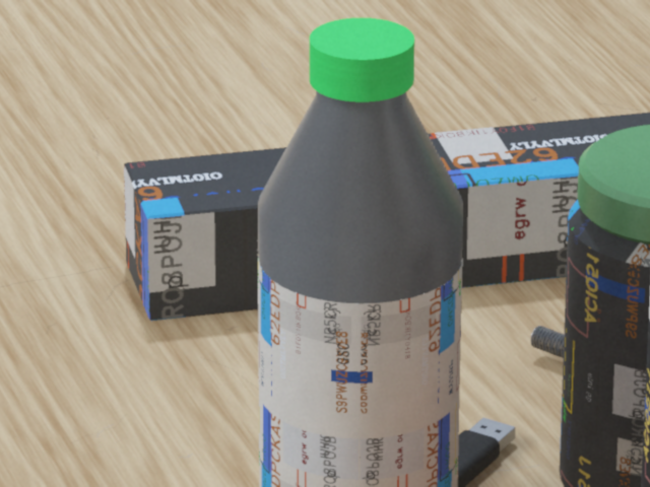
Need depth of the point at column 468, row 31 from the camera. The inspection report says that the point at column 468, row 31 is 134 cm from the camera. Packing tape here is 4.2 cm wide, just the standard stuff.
From what you told me, 134 cm.
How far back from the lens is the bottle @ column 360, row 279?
Depth: 94.9 cm.
